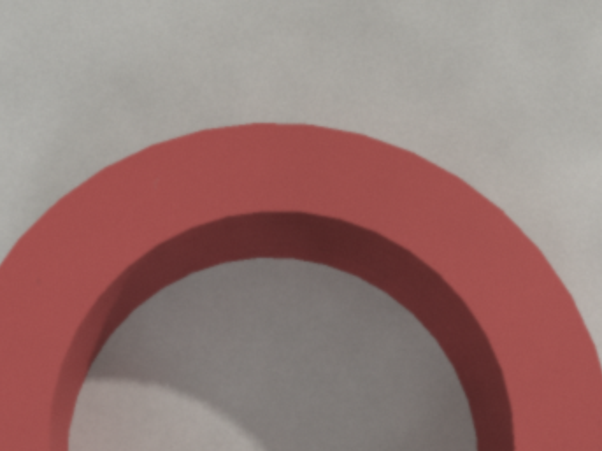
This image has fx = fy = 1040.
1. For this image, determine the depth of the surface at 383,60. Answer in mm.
223 millimeters
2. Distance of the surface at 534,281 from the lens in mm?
181 millimeters
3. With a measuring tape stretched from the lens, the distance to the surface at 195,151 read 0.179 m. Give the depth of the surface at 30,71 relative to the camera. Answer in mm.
208 millimeters
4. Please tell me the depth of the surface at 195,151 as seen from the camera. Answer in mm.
179 millimeters
